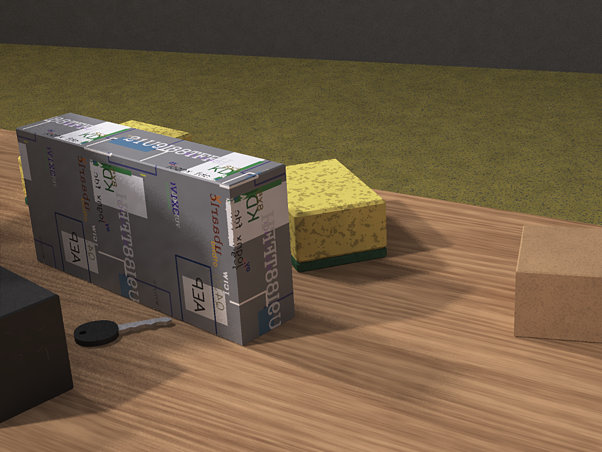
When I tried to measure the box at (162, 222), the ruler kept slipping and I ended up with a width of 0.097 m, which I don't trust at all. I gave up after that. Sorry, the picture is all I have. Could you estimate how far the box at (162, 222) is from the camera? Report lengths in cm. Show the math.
True size ≈ 9.8 cm
Edges: (136, 301), (175, 138)
Size in the image = √((175 - 136)² + (301 - 138)²) = 168 px
Focal length ≈ 1000 px
Depth = focal length × true size / size in the image = 1000 × 9.8 / 168 = 58.3 cm
